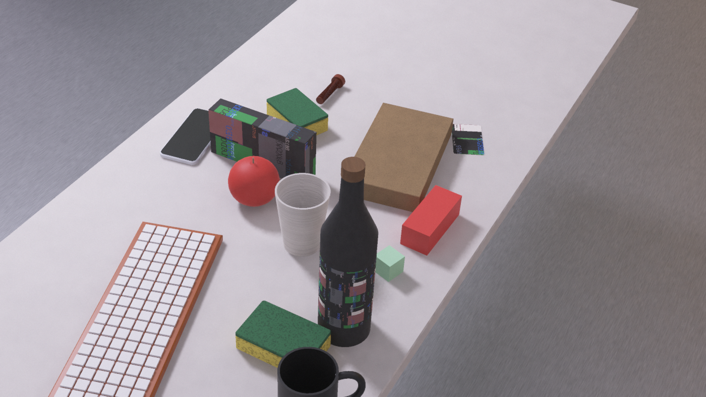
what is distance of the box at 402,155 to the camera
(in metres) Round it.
About 1.6 metres
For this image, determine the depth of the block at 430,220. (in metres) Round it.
About 1.5 metres
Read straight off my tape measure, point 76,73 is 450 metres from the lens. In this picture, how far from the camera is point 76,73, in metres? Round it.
I think there's been a mix-up: it looks like 3.1 metres, not 450 metres.
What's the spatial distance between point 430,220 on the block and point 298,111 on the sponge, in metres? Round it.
About 0.4 metres
